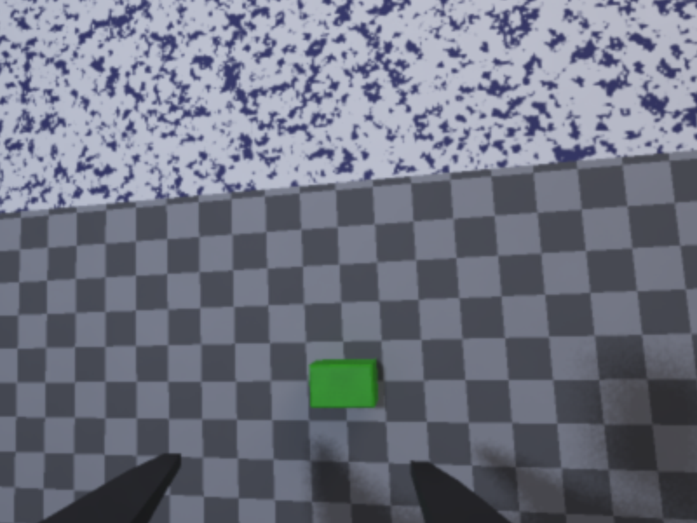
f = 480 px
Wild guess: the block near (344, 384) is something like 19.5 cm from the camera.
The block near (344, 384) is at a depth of 25.7 cm.
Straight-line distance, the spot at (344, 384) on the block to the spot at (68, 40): 29.9 cm.
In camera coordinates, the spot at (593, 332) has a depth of 25.9 cm.
